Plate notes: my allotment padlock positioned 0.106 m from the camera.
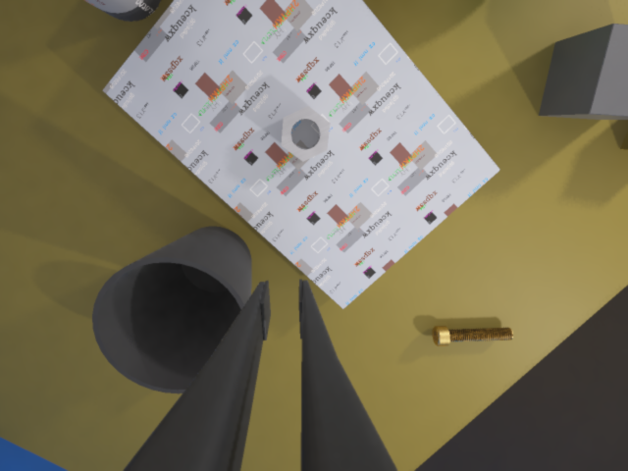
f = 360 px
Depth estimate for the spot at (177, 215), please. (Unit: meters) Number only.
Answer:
0.302
